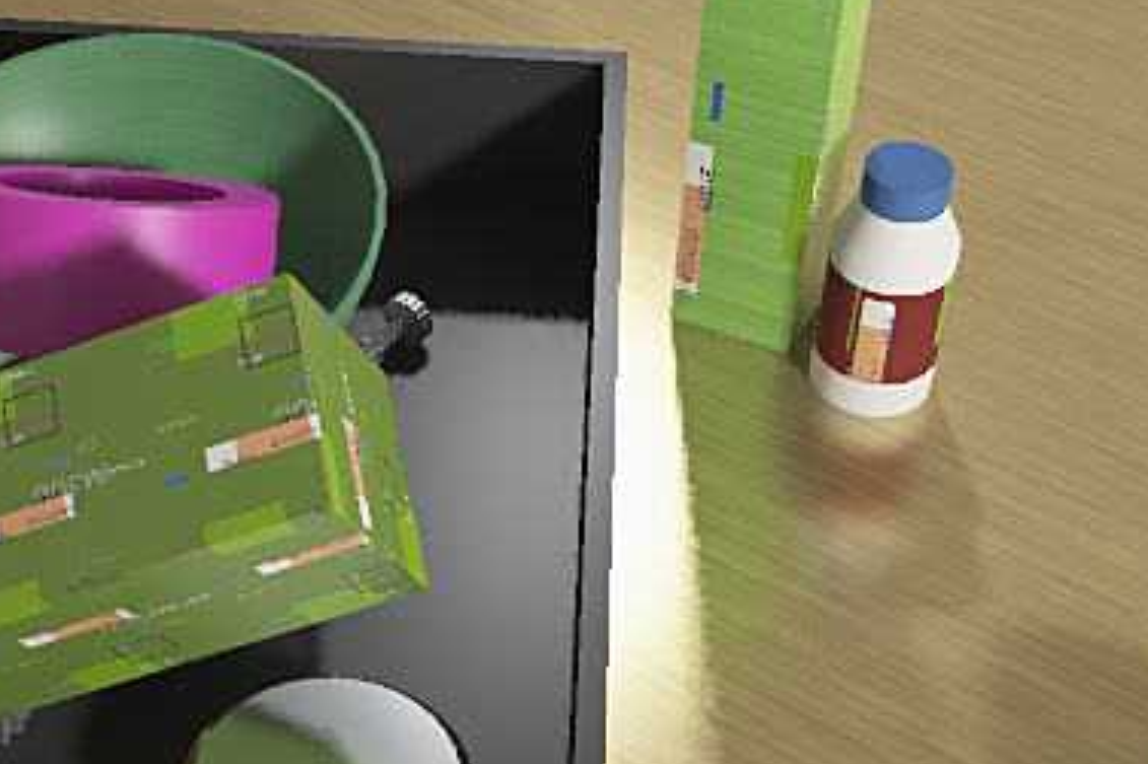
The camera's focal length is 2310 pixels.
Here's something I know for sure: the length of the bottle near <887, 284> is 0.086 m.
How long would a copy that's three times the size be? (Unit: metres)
0.258

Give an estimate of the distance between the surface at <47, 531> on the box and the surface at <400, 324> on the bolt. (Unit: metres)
0.219

